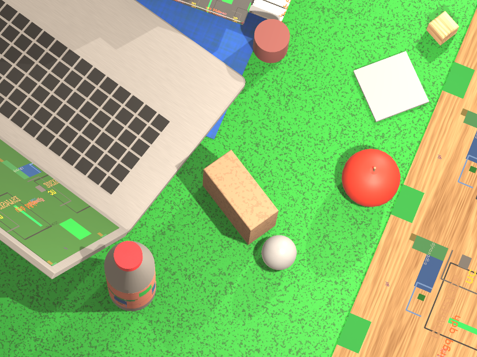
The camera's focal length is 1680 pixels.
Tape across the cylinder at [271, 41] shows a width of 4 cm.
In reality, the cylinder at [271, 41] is 4 cm wide.
